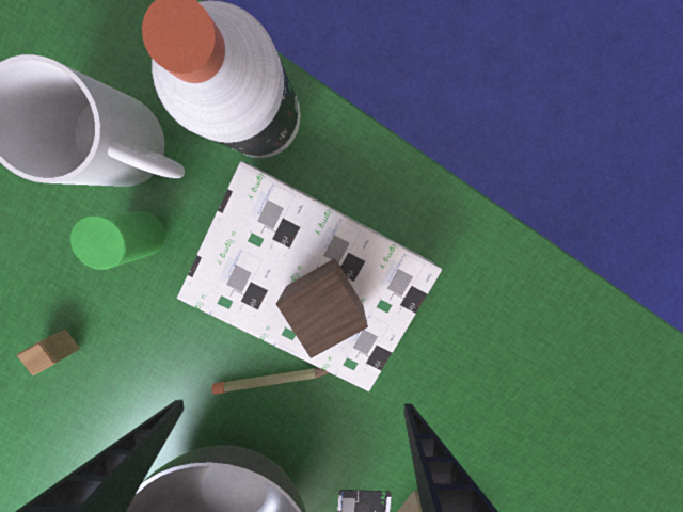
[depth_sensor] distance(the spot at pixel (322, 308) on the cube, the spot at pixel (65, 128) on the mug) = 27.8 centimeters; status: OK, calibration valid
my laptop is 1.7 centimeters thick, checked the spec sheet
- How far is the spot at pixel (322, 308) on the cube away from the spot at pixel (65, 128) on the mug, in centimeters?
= 27.8
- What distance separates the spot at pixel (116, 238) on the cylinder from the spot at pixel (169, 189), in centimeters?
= 7.5
